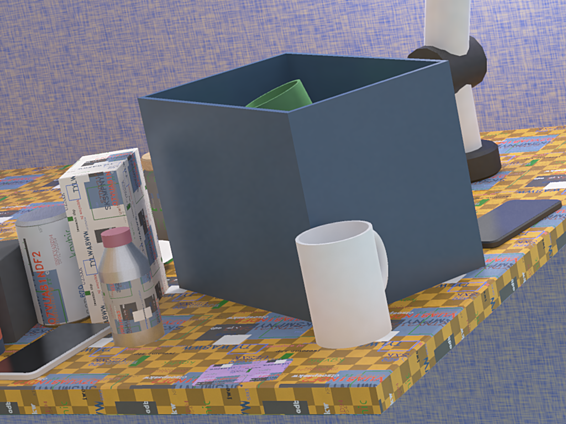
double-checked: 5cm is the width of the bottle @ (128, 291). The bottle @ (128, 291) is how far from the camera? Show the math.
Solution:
Physical span ~ 5.0 cm (given)
Opposite edges: (102, 292), (152, 280)
Apparent span = sqrt((152 - 102)**2 + (292 - 280)**2) = 51 px
Focal length ~ 1950 px
Distance from the camera = focal length * physical span / apparent span = 1950 * 5.0 / 51 = 191.2 cm
